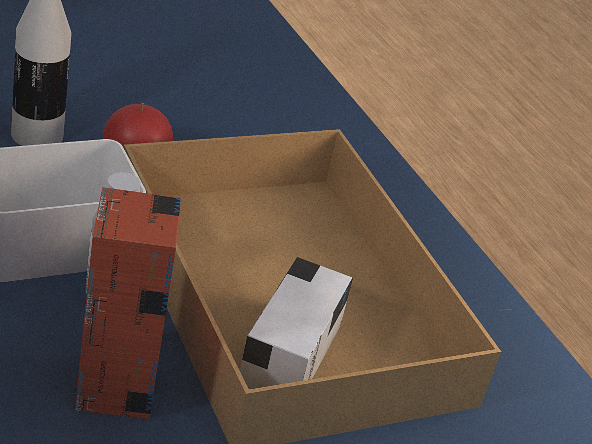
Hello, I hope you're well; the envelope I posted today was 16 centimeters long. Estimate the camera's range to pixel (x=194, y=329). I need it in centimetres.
113.6 centimeters
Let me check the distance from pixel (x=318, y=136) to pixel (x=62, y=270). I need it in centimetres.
34.6 centimeters
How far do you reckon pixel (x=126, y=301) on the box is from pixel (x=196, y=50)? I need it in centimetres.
70.8 centimeters
